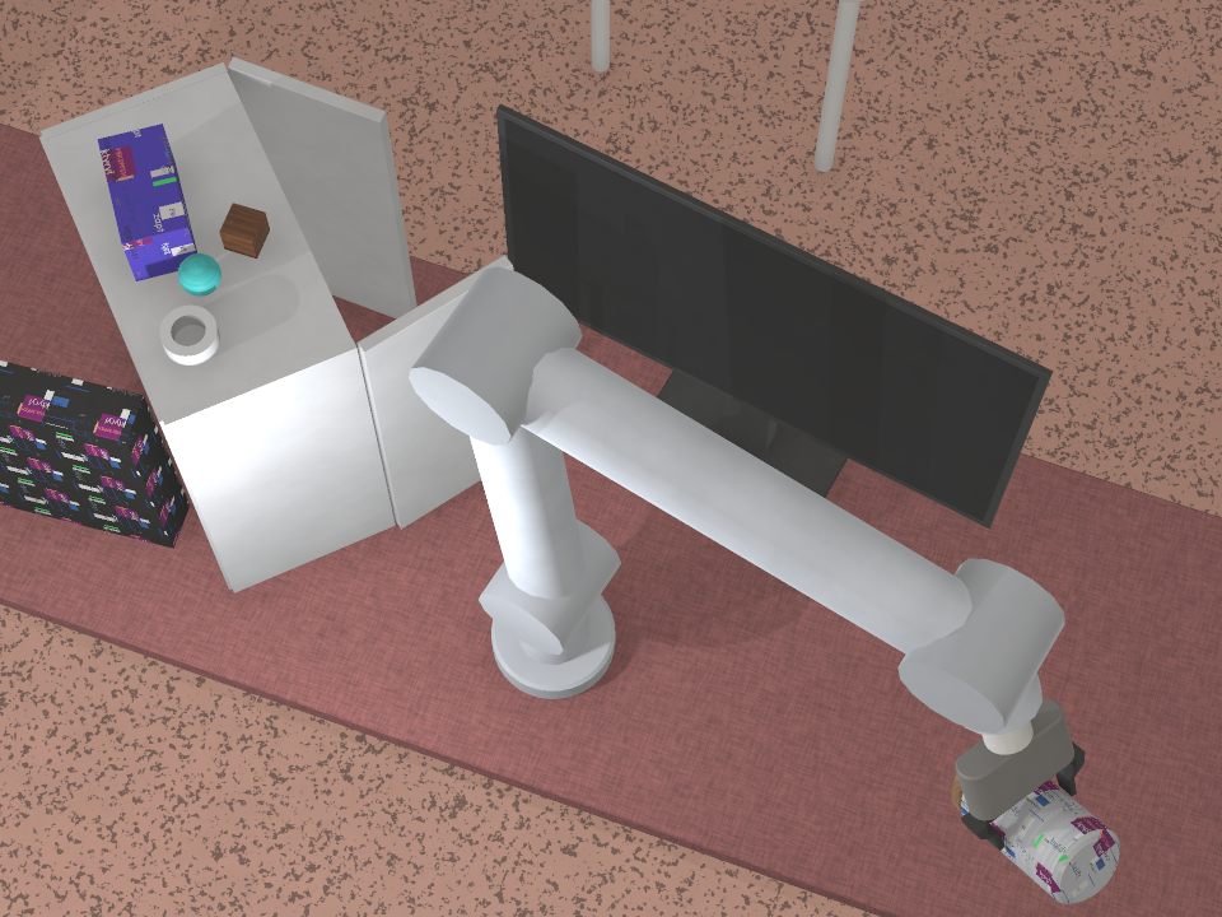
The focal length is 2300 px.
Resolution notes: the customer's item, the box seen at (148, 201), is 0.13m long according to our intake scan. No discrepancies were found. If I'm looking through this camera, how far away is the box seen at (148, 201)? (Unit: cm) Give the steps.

Actual size ~ 13.0 cm, as given
Opposite edges: (131, 132), (165, 273)
Size in pixels = sqrt((165 - 131)**2 + (273 - 132)**2) = 145 px
Distance = focal length * actual size / size in pixels = 2300 * 13.0 / 145 = 206.2 cm
